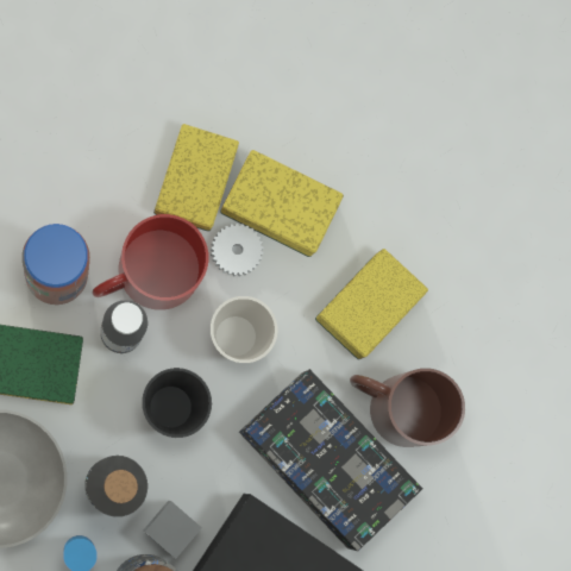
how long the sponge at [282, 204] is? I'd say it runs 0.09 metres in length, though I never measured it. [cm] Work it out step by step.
Distance from the camera ≈ 158.4 cm
Edge pixels: (236, 181), (329, 227)
Size in the image = √((329 − 236)² + (227 − 181)²) = 104 px
Focal length ≈ 1480 px
Real size = distance from the camera × size in the image ÷ focal length = 158.4 × 104 ÷ 1480 = 11.1 cm
